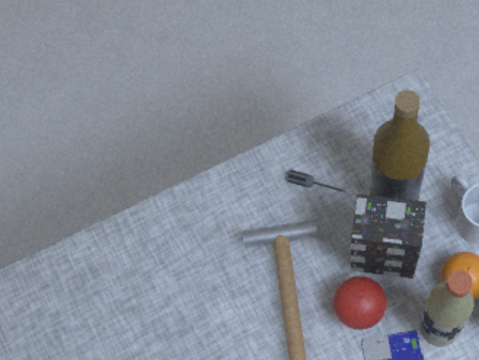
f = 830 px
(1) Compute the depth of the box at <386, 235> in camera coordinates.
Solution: Approximately 1.111 meters.
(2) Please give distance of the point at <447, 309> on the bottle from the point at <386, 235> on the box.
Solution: Around 0.132 meters, point to point.
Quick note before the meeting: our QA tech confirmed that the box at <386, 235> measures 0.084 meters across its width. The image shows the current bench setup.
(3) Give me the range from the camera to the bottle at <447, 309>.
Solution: The depth is 0.976 meters.
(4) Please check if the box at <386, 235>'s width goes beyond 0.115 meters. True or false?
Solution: False.
